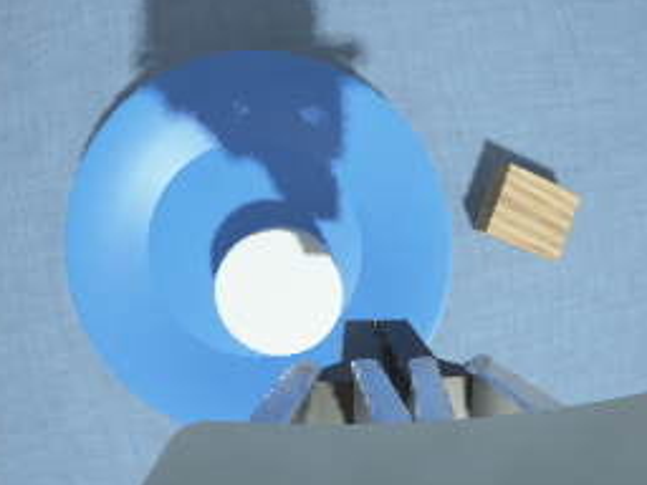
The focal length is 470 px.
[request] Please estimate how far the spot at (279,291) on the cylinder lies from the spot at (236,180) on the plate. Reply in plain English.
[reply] 5.9 centimetres or so.
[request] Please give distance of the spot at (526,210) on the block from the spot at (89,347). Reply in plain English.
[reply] approx 24.1 centimetres
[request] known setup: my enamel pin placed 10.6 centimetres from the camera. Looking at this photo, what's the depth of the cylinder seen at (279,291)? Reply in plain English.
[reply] It's roughly 20.9 centimetres from the lens.
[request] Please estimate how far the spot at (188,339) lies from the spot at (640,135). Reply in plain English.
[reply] Somewhere around 27.4 centimetres.
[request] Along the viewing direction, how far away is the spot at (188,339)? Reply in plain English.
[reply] About 23.2 centimetres.
